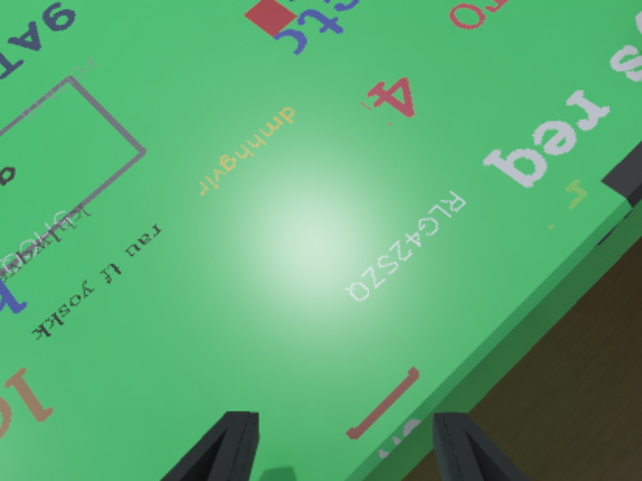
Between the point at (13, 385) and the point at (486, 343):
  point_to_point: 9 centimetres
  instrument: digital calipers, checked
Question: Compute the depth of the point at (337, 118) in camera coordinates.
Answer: 15 centimetres

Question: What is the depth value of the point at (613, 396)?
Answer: 80 centimetres

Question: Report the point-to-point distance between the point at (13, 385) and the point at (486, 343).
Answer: 9 centimetres

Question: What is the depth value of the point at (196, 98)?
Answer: 16 centimetres

